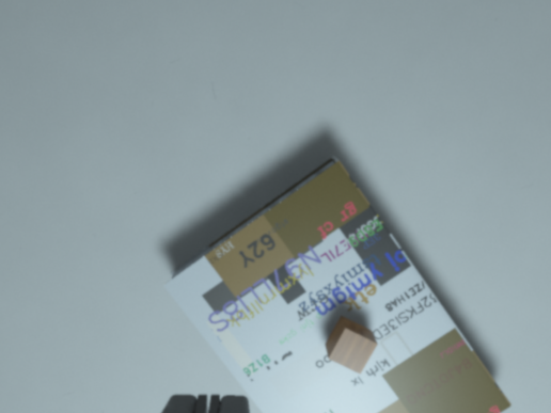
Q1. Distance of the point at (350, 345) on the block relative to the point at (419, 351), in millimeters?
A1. Approximately 51 mm.

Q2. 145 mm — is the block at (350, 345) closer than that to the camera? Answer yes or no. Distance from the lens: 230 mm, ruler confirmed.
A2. No.

